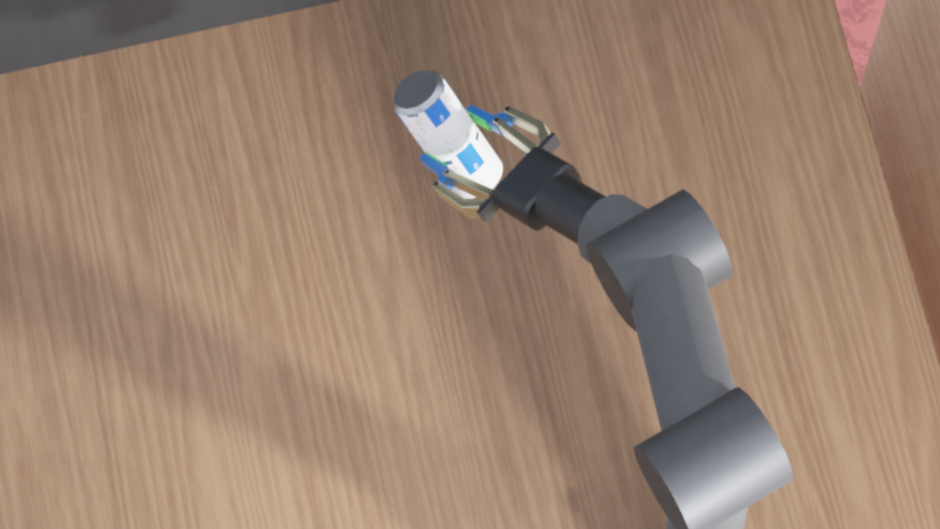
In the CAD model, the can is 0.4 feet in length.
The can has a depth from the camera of 6.7 feet.
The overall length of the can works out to 0.4 feet.
